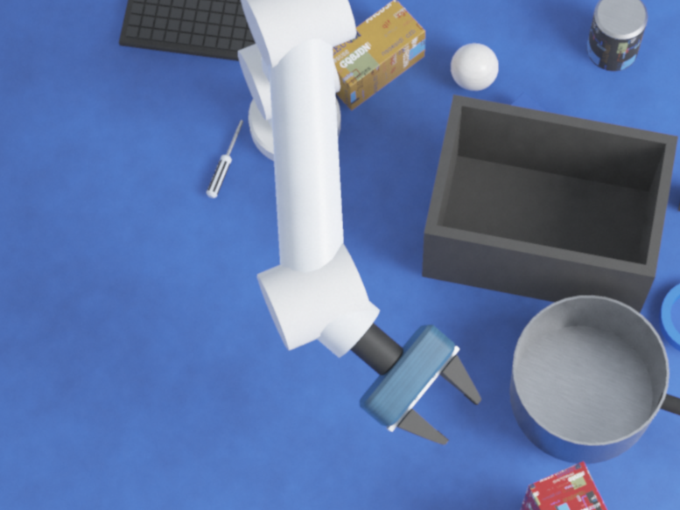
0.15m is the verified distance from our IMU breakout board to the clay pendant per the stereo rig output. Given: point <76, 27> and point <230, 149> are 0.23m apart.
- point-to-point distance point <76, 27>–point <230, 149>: 0.23m
